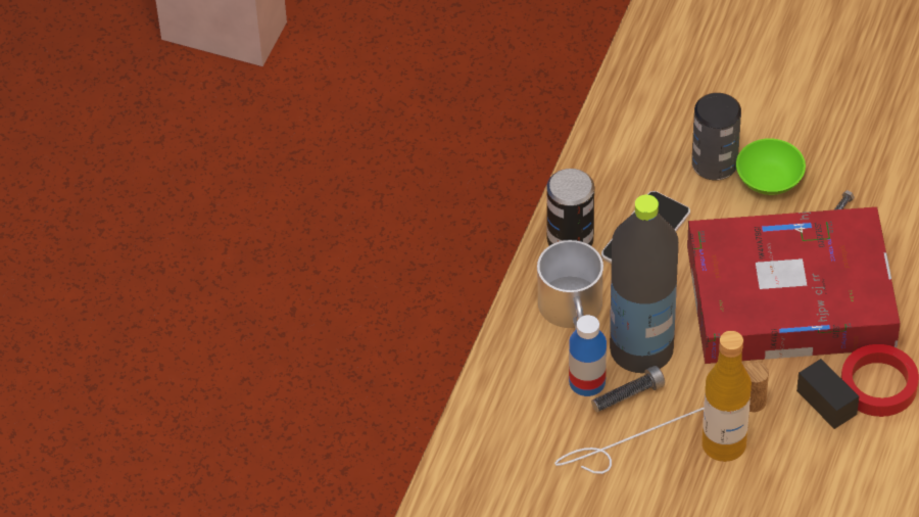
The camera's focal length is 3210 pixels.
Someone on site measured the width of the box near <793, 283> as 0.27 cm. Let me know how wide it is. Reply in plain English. That 0.27 cm doesn't fit this picture. I'd estimate 0.27 metres.
